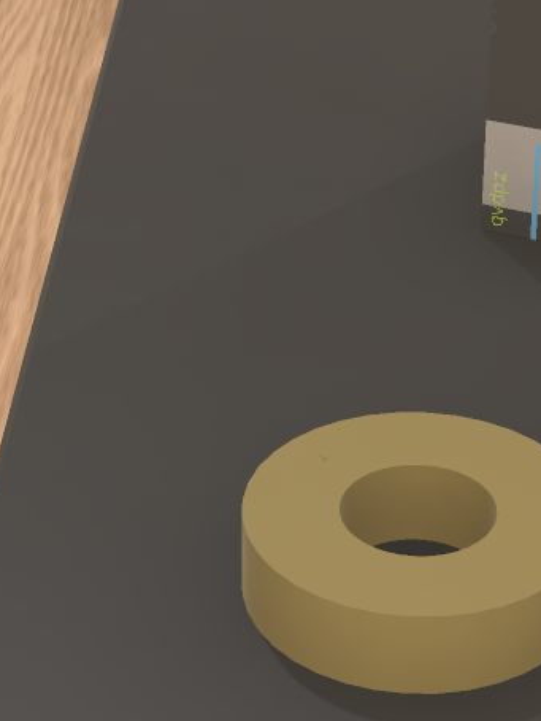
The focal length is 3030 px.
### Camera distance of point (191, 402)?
About 0.678 metres.

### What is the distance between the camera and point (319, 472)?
About 0.622 metres.

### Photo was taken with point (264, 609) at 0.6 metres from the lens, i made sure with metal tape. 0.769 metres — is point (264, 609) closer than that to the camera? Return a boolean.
True

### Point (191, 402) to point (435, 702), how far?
About 0.117 metres.

